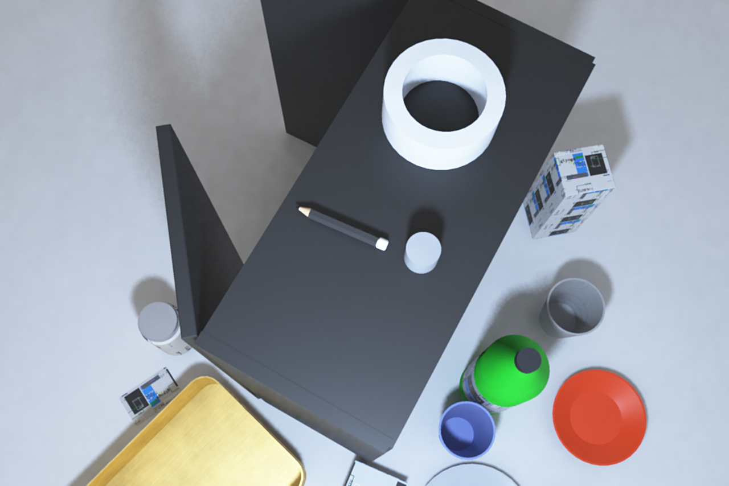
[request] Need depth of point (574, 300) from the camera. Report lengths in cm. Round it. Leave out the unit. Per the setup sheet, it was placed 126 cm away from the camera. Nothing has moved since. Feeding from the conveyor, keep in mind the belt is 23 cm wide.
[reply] 126
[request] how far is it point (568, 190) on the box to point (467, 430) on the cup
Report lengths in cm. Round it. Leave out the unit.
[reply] 41
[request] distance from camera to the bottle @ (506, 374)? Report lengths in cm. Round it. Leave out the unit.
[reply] 99
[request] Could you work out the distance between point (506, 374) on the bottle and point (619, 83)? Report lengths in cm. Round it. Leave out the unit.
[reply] 68
